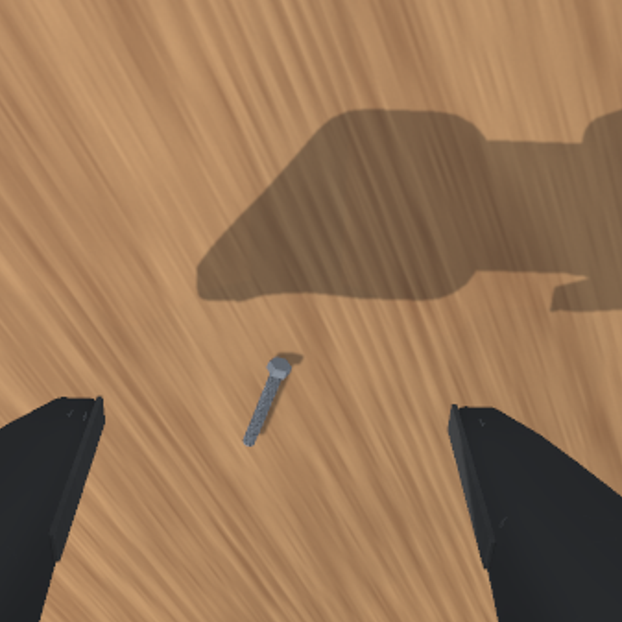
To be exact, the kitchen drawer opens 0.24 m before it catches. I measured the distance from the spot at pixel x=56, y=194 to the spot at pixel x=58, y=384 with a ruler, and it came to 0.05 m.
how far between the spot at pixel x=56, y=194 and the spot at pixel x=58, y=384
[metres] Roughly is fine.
0.05 m
